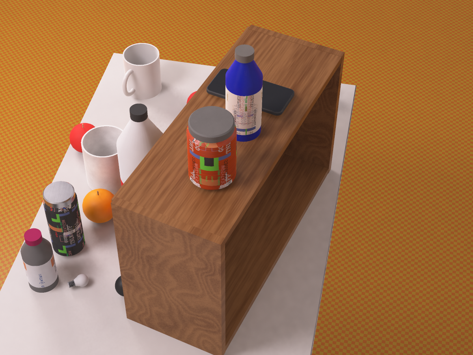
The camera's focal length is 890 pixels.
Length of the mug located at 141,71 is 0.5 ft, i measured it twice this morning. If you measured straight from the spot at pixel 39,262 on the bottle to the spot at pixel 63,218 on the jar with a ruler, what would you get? 0.4 ft
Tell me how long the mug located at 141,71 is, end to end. 0.5 ft
